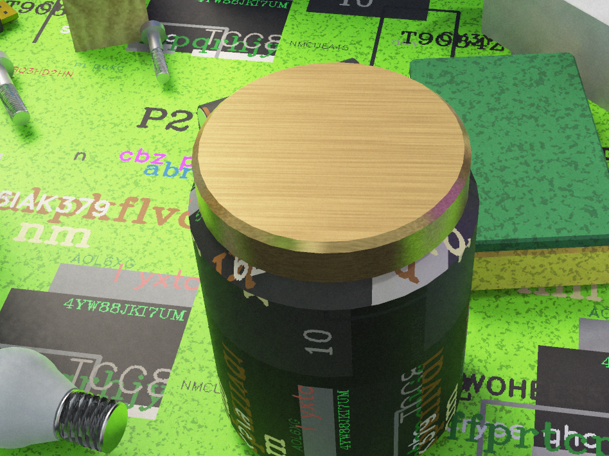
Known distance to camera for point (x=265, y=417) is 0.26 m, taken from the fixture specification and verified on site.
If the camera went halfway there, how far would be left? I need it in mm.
130 mm
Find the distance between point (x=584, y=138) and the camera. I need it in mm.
327 mm
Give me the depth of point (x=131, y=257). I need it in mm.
334 mm
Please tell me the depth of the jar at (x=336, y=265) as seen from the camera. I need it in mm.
216 mm
